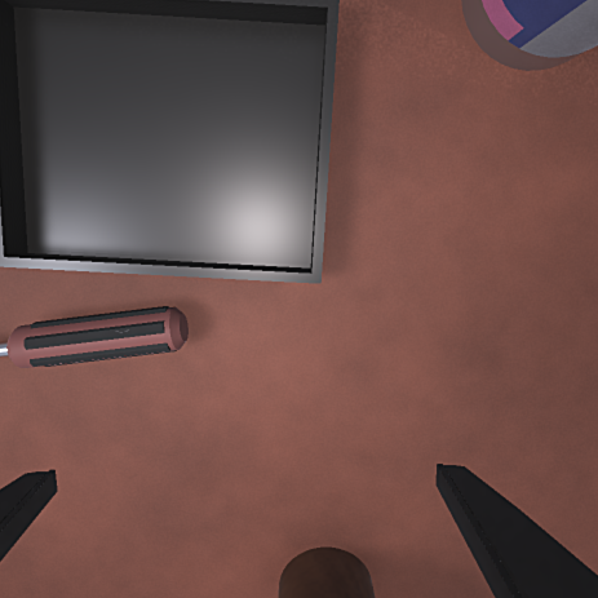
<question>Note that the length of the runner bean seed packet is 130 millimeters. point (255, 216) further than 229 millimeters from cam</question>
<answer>no</answer>
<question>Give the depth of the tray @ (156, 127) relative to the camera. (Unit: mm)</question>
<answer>160 millimeters</answer>
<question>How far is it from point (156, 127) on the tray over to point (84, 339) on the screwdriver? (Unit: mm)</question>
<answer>89 millimeters</answer>
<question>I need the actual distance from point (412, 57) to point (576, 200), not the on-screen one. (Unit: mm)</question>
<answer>90 millimeters</answer>
